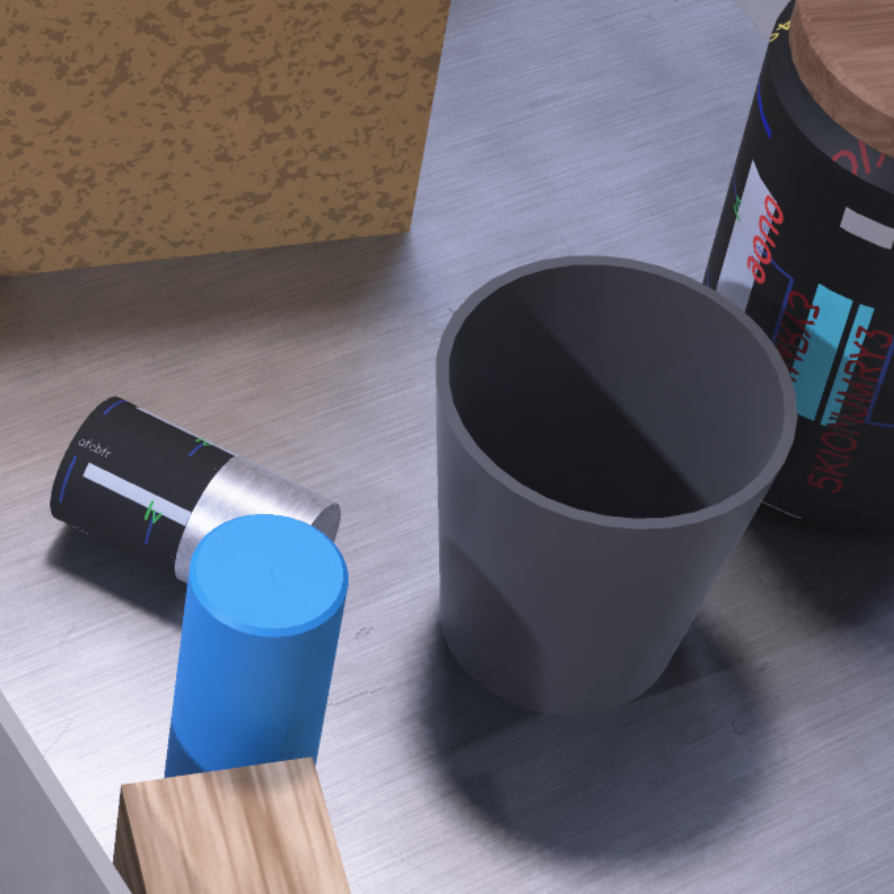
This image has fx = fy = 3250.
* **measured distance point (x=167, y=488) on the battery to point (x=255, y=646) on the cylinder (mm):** 92
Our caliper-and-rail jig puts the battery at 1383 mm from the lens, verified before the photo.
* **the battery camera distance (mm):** 1383
